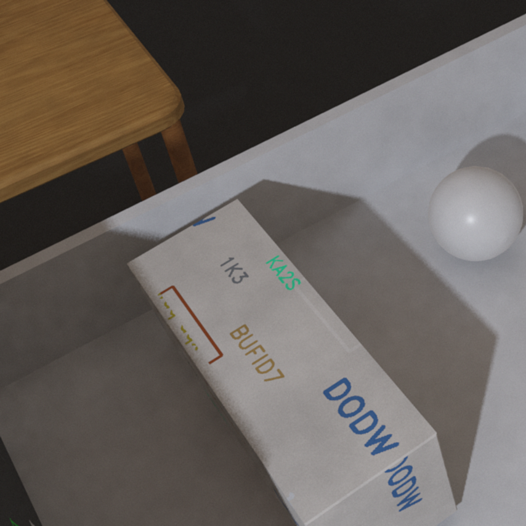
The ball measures 5.5 cm across.
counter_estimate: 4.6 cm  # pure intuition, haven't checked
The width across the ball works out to 5.5 cm.
